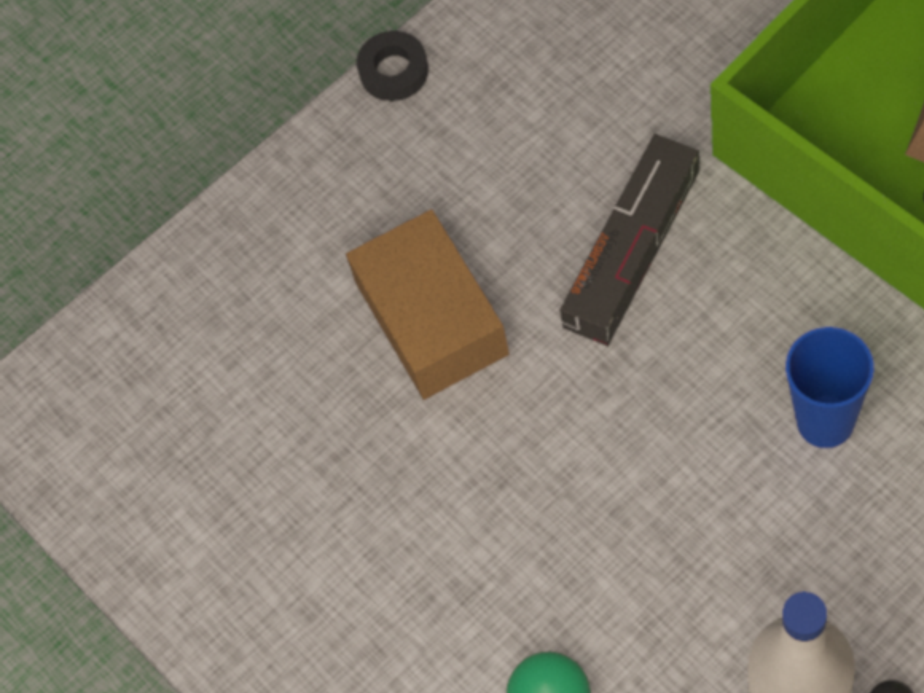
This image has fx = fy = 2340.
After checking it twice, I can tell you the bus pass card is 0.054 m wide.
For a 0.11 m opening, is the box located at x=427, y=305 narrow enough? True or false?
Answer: True
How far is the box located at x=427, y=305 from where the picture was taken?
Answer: Looks like 1.95 m.
